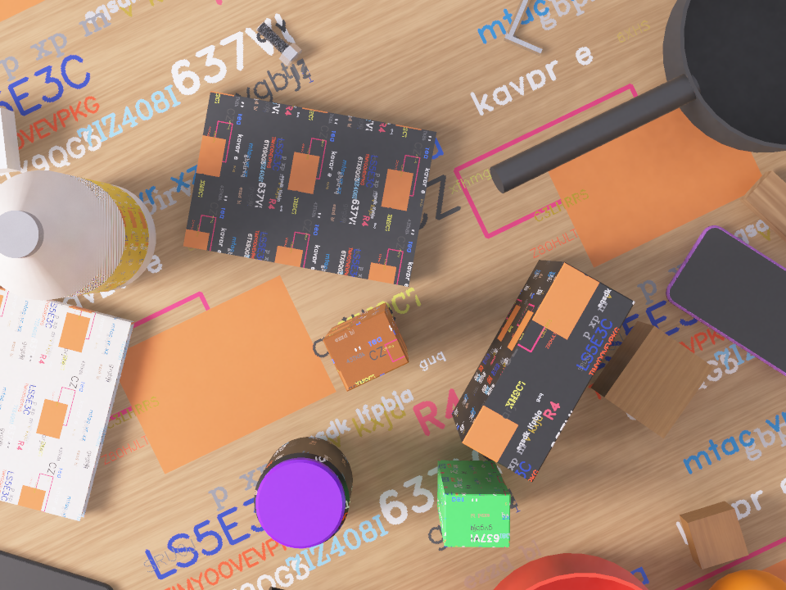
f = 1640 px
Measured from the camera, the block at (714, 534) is 51.5 inches away.
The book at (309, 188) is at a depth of 51.8 inches.
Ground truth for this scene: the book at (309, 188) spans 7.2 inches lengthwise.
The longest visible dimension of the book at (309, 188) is 7.2 inches.
